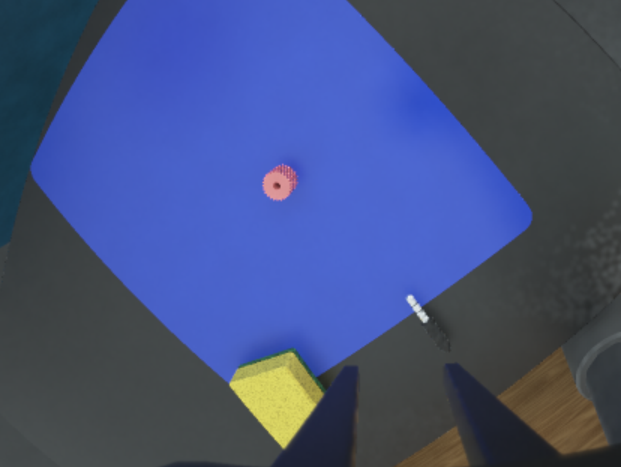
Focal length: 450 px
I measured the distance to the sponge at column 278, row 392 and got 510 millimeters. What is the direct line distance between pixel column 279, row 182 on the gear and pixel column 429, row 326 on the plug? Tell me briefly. It comes to 216 millimeters.
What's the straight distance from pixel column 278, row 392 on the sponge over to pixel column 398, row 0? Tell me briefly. It comes to 440 millimeters.
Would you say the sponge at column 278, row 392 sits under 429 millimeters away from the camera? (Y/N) N
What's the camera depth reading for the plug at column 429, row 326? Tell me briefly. 456 millimeters.
